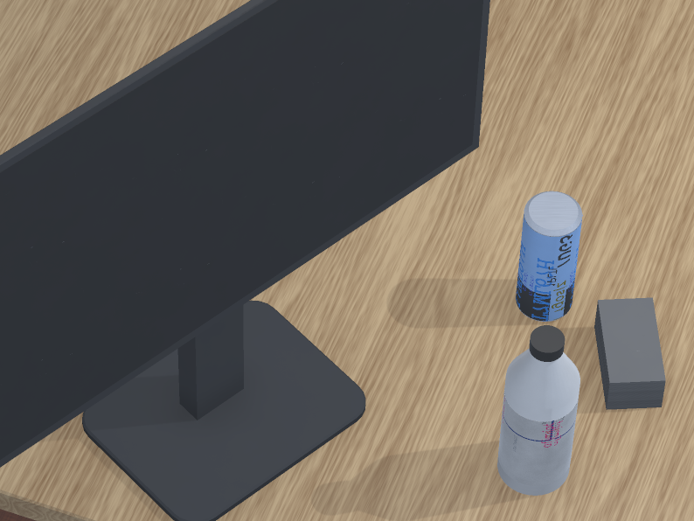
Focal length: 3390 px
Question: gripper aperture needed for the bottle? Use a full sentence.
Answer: The bottle has a width of 0.06m.

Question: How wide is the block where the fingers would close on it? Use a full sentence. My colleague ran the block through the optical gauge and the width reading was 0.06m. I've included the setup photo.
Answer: The width across the block works out to 0.06m.

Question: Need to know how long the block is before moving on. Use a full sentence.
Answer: Along its longest axis, the block measures 0.11m.

